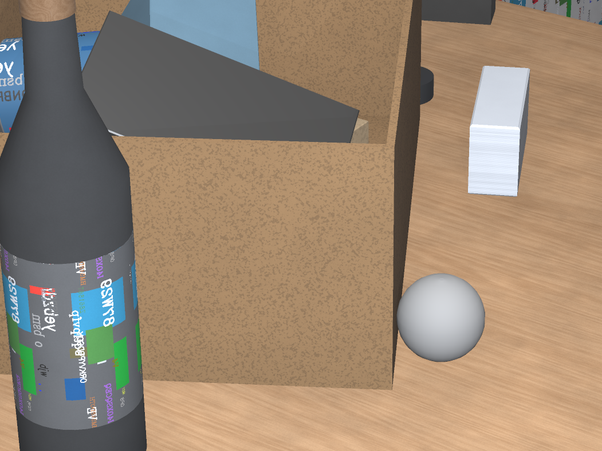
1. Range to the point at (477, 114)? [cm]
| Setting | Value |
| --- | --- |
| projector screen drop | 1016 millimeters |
Roughly 145.5 cm from the viewpoint.
